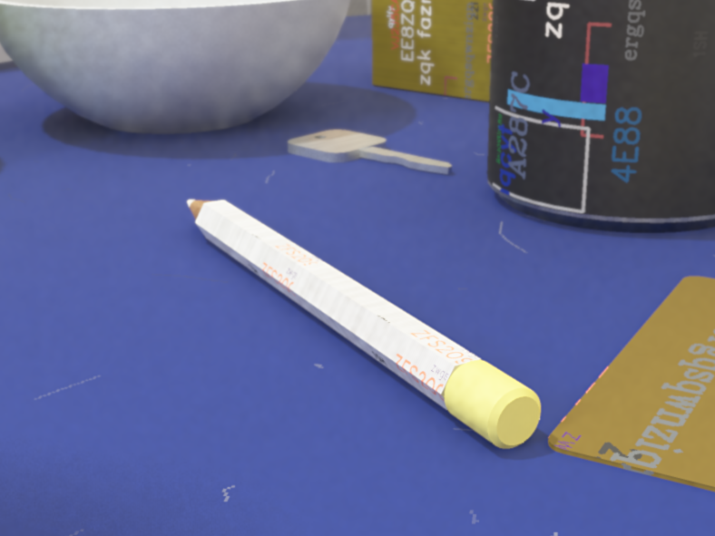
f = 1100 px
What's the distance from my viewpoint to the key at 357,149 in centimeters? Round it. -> 34 centimeters
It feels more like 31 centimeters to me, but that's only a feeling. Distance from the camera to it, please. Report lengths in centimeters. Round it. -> 34 centimeters
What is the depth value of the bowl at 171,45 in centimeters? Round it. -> 33 centimeters
